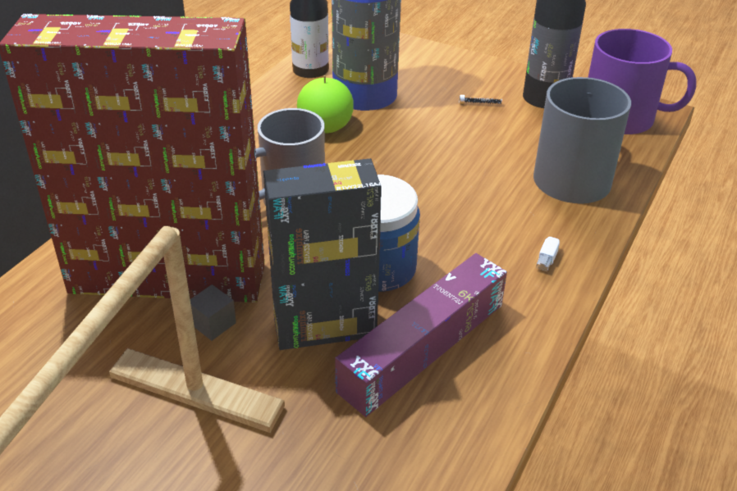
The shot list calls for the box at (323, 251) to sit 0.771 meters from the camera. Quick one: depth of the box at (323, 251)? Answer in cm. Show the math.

Real size ≈ 9.5 cm
Opposite edges: (270, 258), (379, 250)
Size in pixels = √((379 − 270)² + (258 − 250)²) = 109 px
Focal length ≈ 840 px
Distance = focal length × real size ÷ size in pixels = 840 × 9.5 ÷ 109 = 73.2 cm
